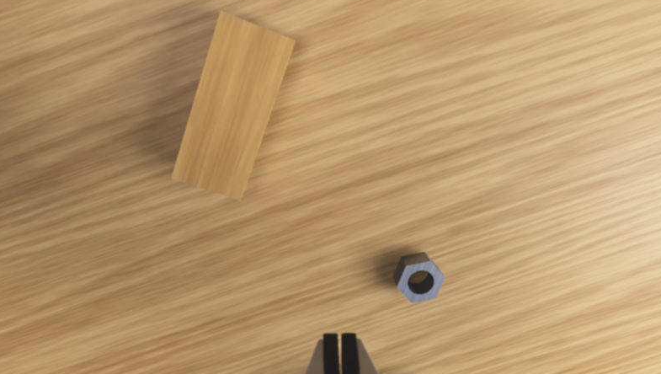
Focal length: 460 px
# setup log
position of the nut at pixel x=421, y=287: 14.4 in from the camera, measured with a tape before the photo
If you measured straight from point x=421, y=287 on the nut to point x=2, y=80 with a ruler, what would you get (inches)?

13.2 in.

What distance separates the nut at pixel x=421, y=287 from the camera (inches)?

14.4 in.

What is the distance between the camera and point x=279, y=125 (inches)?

13 in.

